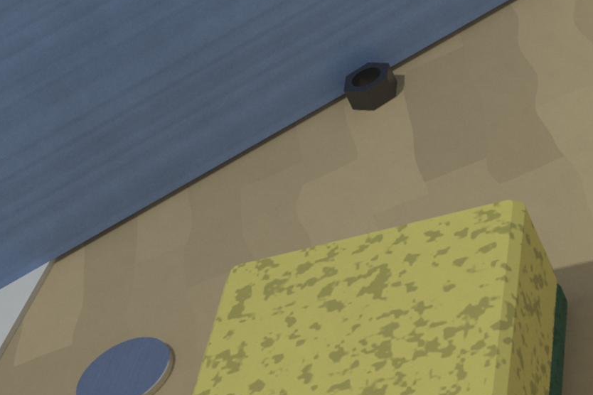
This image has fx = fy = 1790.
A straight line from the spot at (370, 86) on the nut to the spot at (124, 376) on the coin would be 109 mm long.
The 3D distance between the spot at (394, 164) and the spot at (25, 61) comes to 100 mm.
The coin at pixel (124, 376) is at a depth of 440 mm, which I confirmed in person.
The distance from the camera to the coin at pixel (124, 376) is 440 mm.
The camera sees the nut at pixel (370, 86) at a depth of 491 mm.
